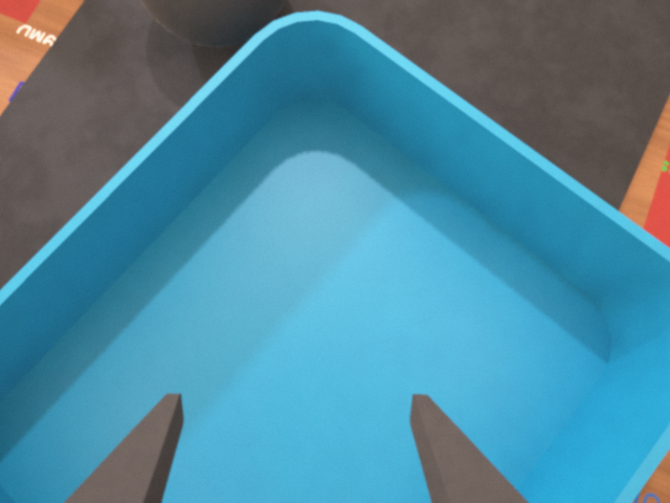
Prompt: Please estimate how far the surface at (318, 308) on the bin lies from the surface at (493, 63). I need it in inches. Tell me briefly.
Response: Approximately 5.2 inches.

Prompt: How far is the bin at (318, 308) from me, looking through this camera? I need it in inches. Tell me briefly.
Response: It's about 7.8 inches away.

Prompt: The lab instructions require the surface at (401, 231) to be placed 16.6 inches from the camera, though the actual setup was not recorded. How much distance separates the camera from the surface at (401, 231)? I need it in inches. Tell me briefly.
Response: Depth: 8.1 inches.

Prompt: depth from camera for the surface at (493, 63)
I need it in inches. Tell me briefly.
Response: Close to 9 inches.

